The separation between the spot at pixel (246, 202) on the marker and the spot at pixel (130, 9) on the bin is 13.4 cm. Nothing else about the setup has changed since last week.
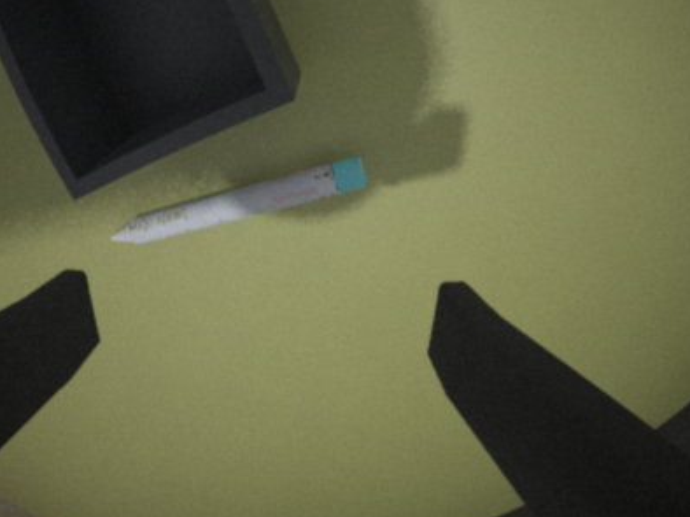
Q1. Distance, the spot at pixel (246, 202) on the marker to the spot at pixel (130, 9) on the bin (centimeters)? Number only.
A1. 13.4

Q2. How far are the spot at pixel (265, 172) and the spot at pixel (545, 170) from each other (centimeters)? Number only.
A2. 18.8

